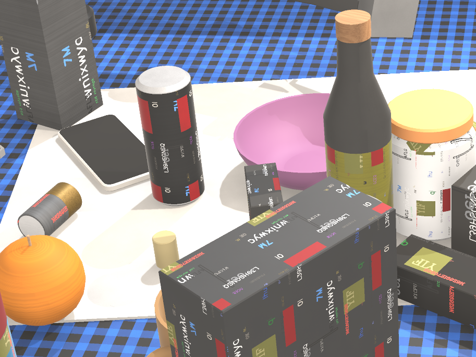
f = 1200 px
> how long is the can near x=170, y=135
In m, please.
0.14
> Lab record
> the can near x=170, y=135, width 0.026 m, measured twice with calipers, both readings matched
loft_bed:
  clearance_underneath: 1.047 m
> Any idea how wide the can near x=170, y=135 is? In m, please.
0.026
